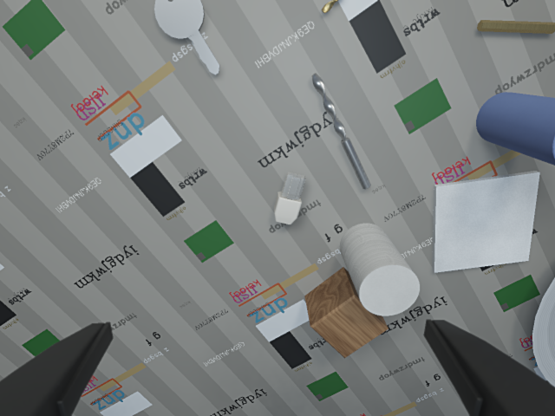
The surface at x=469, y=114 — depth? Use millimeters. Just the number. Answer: 234
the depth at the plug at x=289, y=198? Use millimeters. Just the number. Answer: 236
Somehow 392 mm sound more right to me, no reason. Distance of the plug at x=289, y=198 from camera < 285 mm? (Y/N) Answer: Y
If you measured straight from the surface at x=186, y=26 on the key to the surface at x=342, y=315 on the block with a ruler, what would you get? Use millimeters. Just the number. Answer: 197
